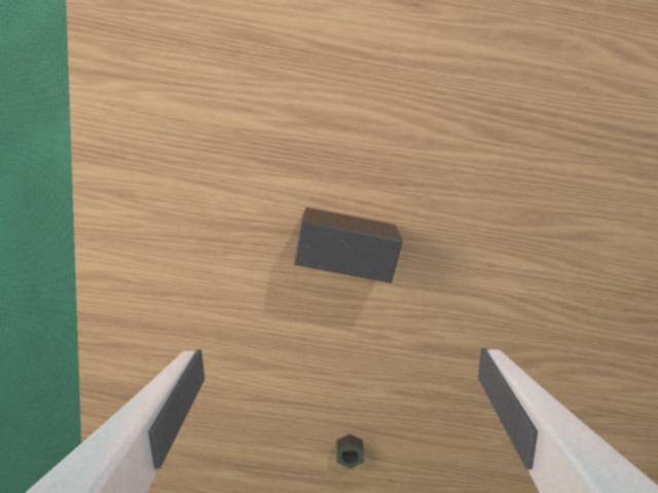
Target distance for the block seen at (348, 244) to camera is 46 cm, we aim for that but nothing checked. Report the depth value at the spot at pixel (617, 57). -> 38.6 cm, roughly.
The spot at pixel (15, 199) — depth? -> About 108.5 cm from the camera.
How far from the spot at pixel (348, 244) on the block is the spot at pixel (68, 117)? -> Looks like 94.1 cm.
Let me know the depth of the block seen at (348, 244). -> 38.7 cm, roughly.
